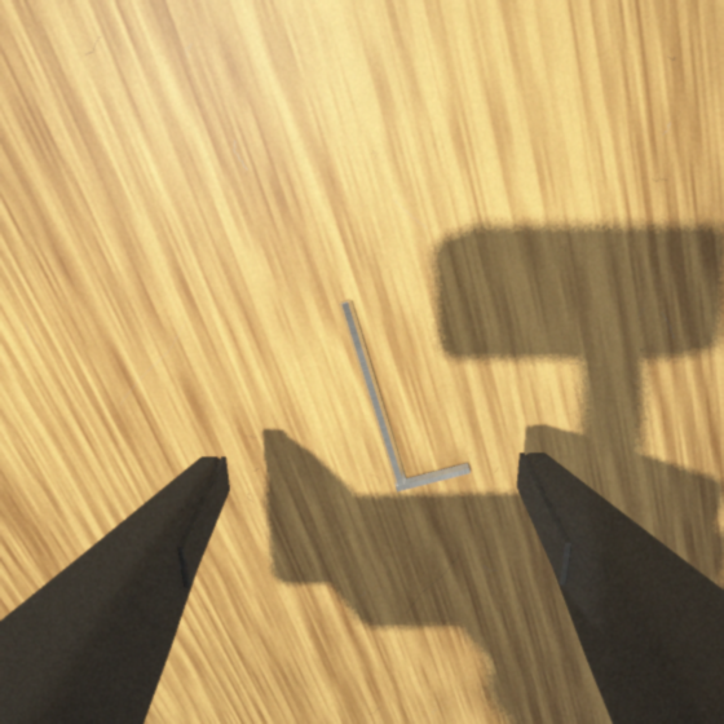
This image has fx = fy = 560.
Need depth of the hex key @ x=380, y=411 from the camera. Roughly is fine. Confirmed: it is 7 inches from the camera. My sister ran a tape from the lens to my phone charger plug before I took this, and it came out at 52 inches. 7 inches
